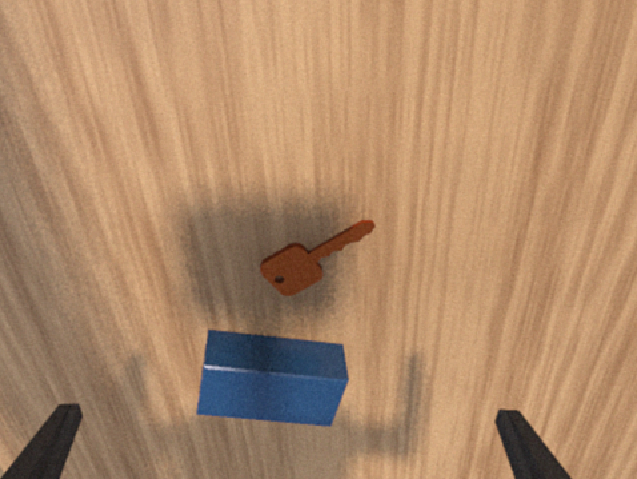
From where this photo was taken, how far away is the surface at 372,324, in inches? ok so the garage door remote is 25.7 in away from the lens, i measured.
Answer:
9.2
